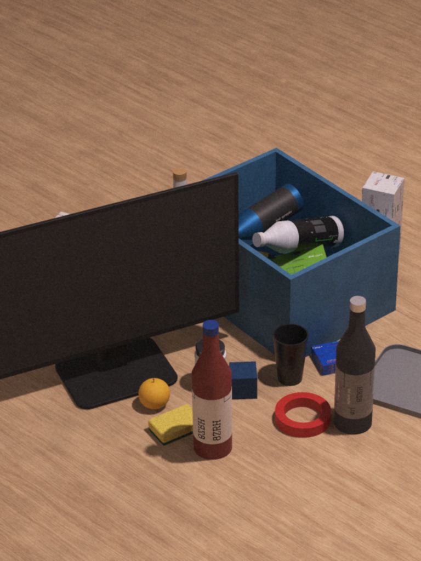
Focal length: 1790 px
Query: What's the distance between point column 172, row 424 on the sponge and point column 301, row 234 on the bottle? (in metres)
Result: About 0.53 m.
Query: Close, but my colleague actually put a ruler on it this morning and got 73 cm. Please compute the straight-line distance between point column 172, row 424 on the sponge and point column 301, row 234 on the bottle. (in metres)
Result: 0.73 m.
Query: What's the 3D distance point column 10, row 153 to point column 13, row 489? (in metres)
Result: About 1.67 m.
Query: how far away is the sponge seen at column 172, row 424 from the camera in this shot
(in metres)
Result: About 4.86 m.
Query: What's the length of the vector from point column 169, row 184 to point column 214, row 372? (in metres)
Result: About 1.38 m.
